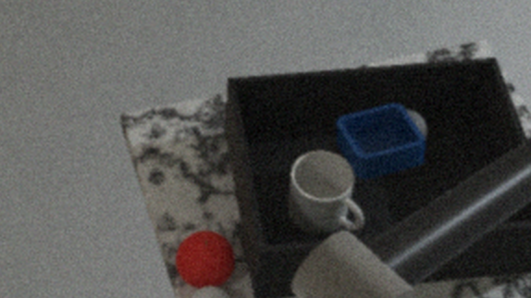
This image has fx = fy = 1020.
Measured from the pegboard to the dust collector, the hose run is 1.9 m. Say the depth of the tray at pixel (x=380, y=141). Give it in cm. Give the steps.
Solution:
Actual size ≈ 11.4 cm
Endpoints: (341, 151), (418, 131)
Size in pixels = √((418 - 341)² + (151 - 131)²) = 80 px
Depth = focal length × actual size / size in pixels = 1020 × 11.4 / 80 = 145.3 cm
